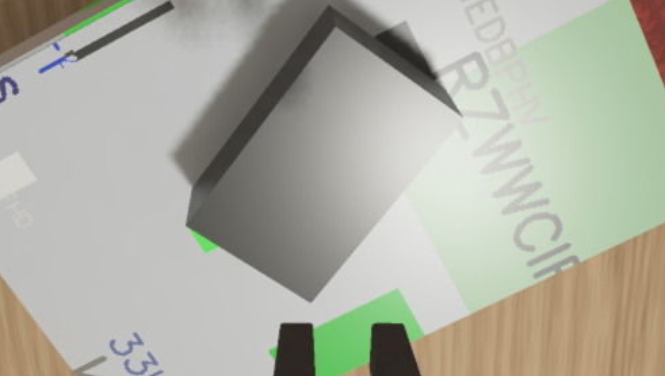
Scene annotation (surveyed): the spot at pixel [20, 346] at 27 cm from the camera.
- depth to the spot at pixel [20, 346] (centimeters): 27
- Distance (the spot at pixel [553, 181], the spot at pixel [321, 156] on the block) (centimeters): 6.5
